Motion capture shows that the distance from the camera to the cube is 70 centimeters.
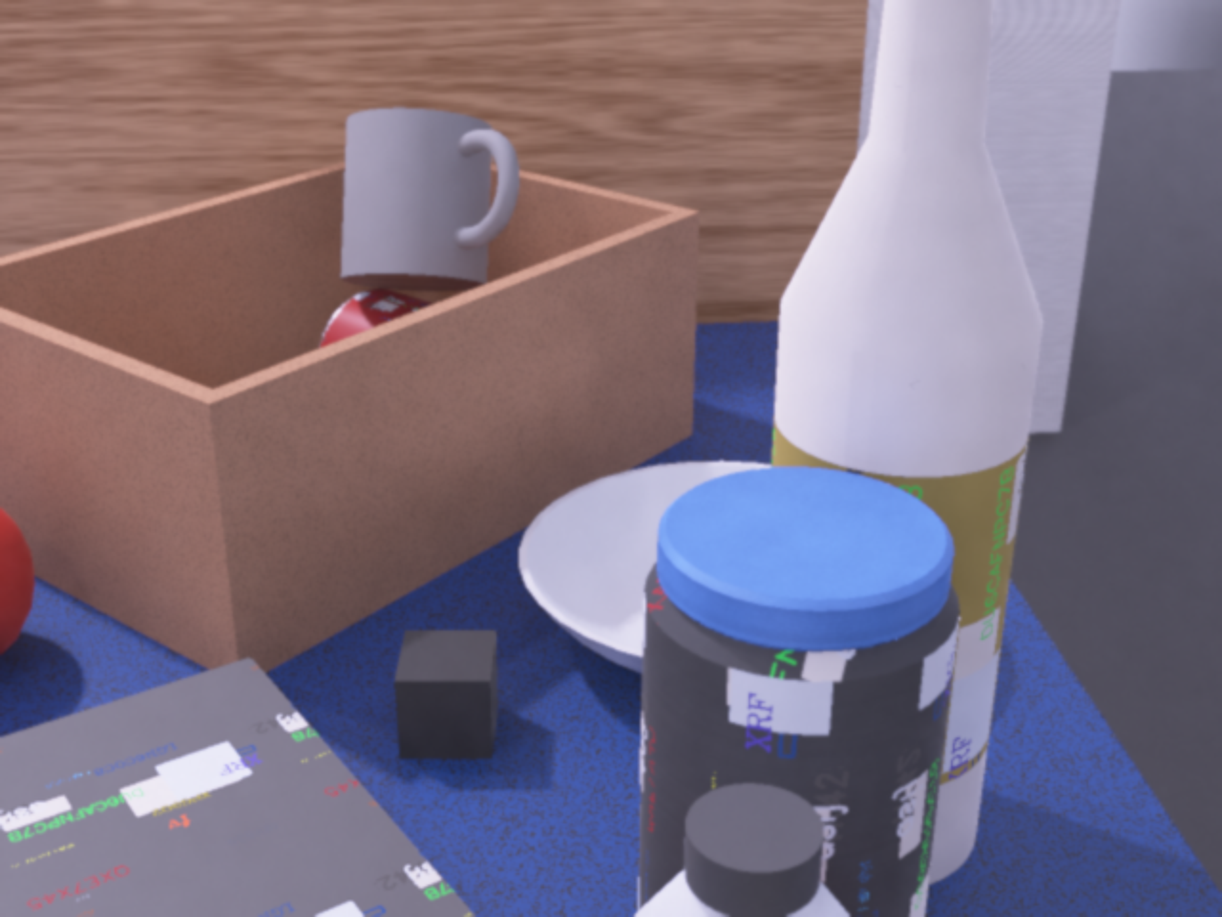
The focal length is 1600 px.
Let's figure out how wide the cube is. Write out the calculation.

Distance ≈ 70.0 cm (as stated)
Edge pixels: (396, 695), (497, 695)
Size in pixels = 497 − 396 = 101 px
Physical size = distance × size in pixels / focal length = 70.0 × 101 / 1600 = 4.4 cm
